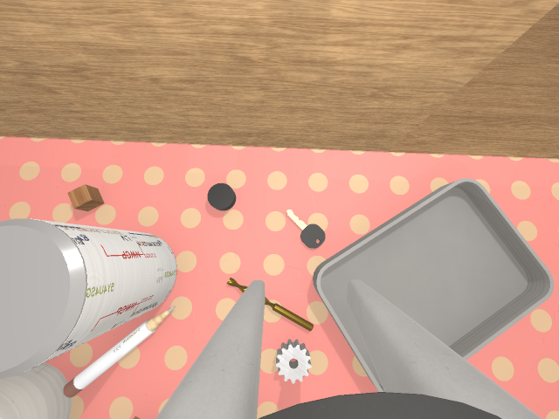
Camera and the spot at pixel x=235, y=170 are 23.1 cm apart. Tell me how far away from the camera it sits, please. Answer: 23.1 cm.
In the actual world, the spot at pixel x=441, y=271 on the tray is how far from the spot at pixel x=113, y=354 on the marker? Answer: Roughly 30.1 cm.
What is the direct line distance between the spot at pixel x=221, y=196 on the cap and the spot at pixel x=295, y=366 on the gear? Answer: Roughly 16.4 cm.
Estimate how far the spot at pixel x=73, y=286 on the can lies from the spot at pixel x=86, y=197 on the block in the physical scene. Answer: Roughly 13.7 cm.
